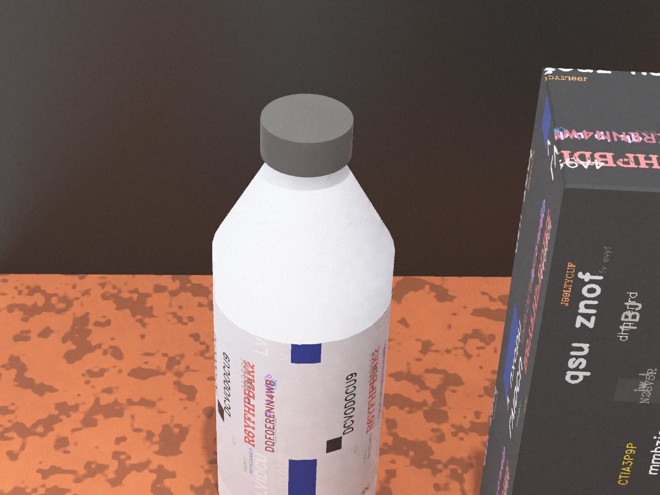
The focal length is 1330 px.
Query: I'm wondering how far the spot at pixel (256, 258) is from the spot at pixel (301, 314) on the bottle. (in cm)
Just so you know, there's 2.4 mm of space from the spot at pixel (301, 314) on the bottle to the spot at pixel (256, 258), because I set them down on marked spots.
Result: About 2.4 cm, going by the photo. Is 2.4 mm a typo?
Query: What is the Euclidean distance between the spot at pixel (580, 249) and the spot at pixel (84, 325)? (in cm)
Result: 31 cm
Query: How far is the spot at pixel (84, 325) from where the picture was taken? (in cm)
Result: 60.4 cm
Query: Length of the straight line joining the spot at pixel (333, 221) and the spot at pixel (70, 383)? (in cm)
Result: 19.3 cm
